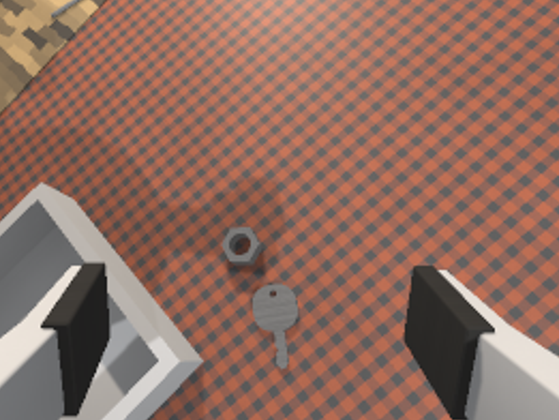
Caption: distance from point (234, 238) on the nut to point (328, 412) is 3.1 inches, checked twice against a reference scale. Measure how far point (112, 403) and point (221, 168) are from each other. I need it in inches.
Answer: 4.6 inches.
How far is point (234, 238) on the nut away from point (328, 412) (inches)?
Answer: 3.1 inches.
